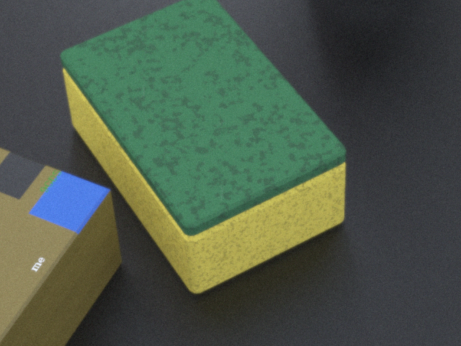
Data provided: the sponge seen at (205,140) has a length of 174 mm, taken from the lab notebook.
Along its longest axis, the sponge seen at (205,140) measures 174 mm.
